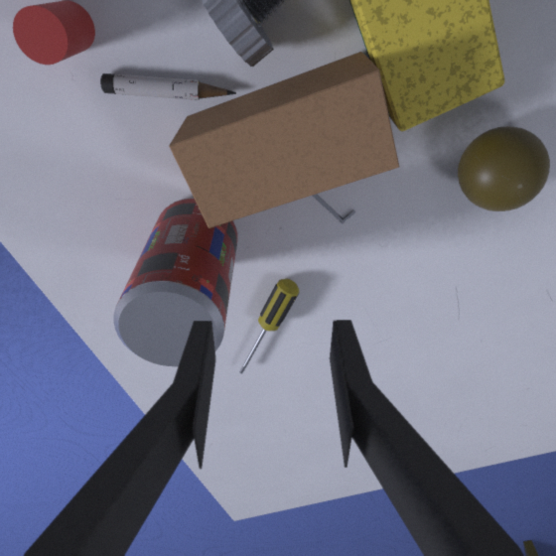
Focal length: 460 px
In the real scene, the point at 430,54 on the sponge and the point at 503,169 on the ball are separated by 0.08 meters, point to point.
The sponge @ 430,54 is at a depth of 0.27 meters.
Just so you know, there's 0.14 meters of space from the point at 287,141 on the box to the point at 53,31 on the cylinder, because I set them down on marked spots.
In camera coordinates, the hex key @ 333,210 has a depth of 0.36 meters.
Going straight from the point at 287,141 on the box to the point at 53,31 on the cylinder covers 0.14 meters.
